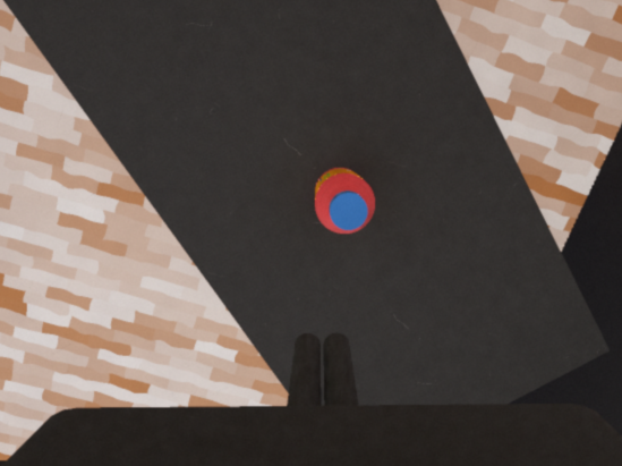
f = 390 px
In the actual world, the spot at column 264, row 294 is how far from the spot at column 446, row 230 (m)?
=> ~0.215 m
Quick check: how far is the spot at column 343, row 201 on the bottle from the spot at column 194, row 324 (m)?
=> They're about 0.255 m apart.
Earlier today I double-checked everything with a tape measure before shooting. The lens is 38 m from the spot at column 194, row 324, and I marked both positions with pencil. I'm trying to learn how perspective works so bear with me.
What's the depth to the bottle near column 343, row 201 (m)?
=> Looks like 0.305 m.
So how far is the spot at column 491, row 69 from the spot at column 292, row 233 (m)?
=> I get 0.263 m.
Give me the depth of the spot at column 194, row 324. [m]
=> It looks closer to 0.456 m, so I'd double-check that 38 m.
